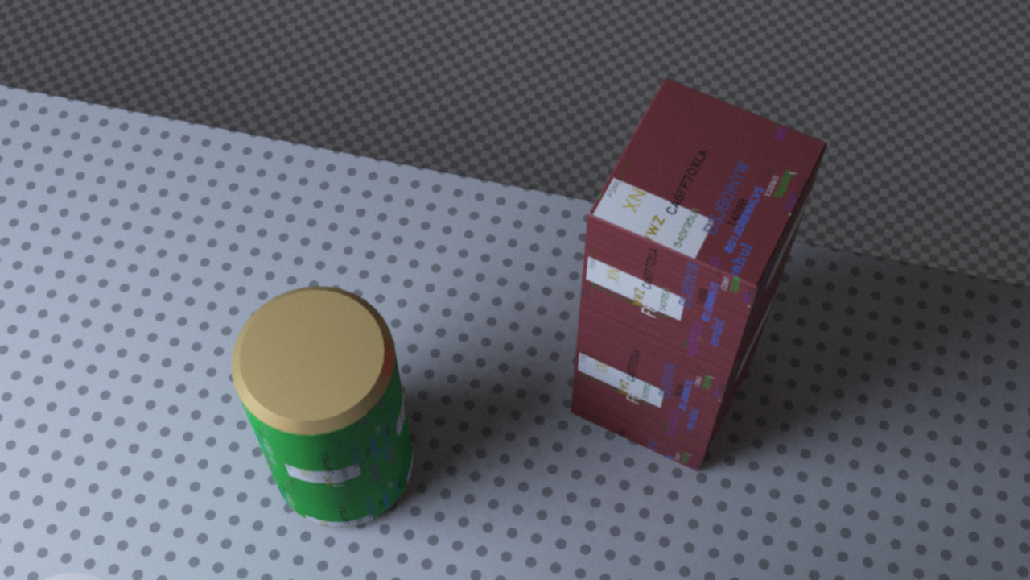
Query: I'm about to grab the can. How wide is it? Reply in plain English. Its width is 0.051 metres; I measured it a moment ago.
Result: 0.051 metres, as you mentioned.
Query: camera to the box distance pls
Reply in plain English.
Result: It's 0.414 metres away.
